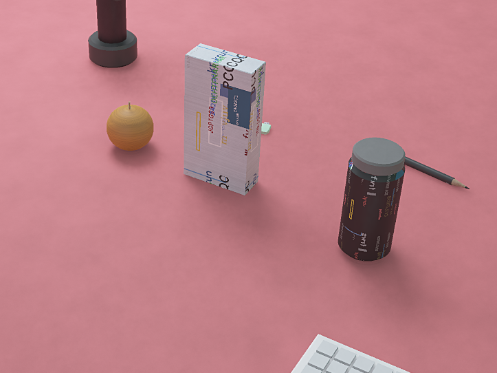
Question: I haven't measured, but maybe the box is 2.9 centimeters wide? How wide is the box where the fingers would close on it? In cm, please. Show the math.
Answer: Depth ≈ 106.5 cm
Endpoints: (184, 116), (261, 122)
Span in pixels = √((261 - 184)² + (122 - 116)²) = 77 px
Focal length ≈ 890 px
True span = depth × span in pixels / focal length = 106.5 × 77 / 890 = 9.2 cm
